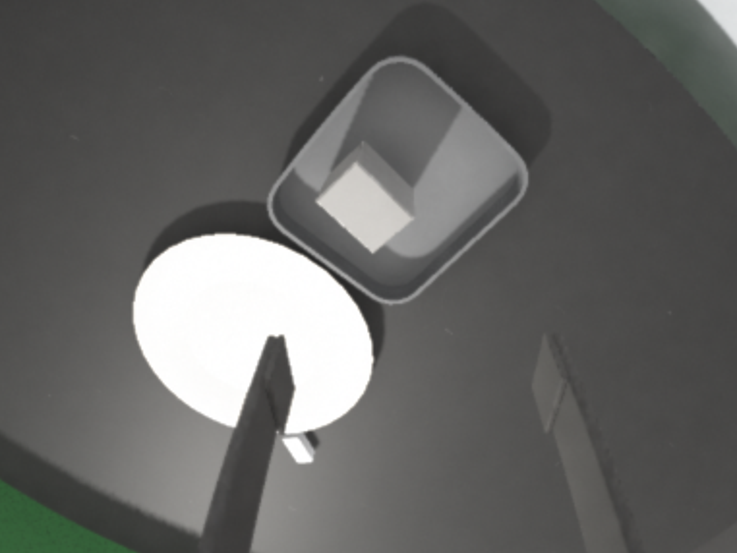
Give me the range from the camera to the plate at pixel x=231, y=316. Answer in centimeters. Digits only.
42.5
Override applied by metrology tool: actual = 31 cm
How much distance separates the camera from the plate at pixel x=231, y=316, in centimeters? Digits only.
31
